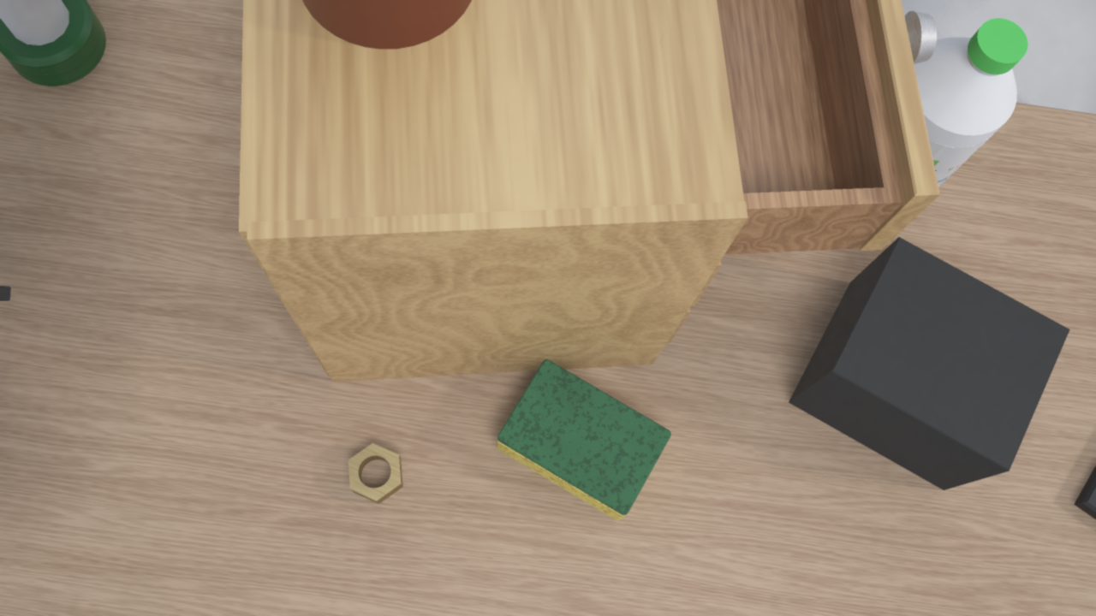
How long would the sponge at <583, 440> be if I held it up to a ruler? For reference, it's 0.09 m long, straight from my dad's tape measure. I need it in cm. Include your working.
Actual size ~ 9.0 cm (your figure)
Answer: 9.0 cm
